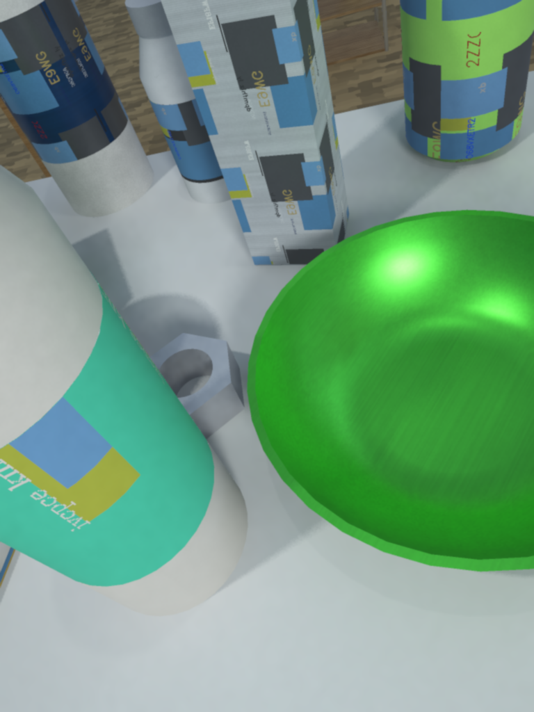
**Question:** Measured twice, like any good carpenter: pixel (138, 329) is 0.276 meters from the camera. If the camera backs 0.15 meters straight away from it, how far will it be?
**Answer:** That would be 0.426 meters.

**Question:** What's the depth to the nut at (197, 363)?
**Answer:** 0.24 meters from the camera.

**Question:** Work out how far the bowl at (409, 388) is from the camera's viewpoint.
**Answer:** Depth: 0.213 meters.

